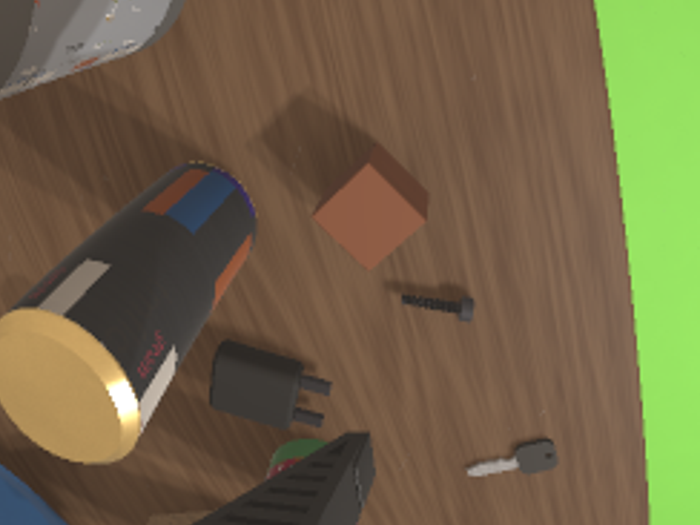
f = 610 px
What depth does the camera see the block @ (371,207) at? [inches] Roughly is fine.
That's 9 inches.
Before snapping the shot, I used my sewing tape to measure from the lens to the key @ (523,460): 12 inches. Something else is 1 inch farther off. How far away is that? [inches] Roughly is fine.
It works out to 13 inches.
